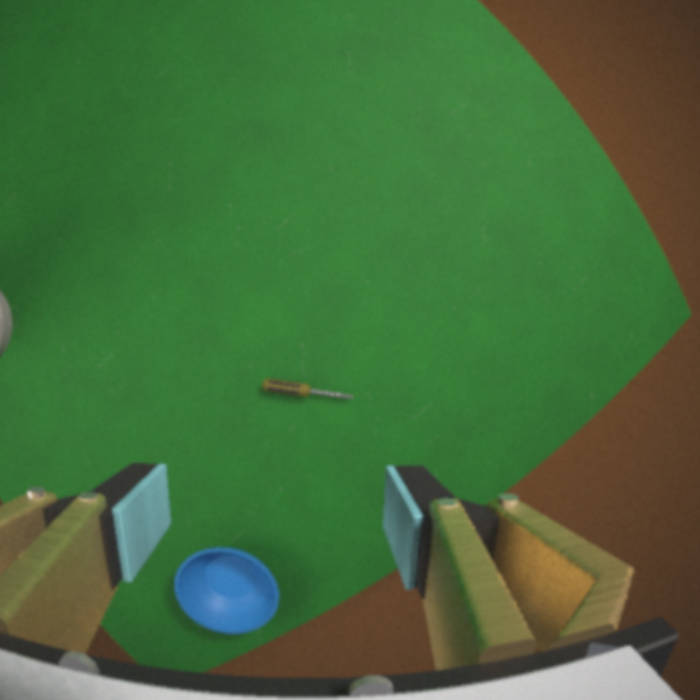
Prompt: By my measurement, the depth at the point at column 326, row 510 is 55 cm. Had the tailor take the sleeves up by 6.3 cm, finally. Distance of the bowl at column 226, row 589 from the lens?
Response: 53.9 cm.

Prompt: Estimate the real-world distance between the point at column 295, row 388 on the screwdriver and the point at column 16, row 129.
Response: 56.3 cm.

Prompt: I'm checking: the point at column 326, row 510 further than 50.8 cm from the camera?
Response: Yes.

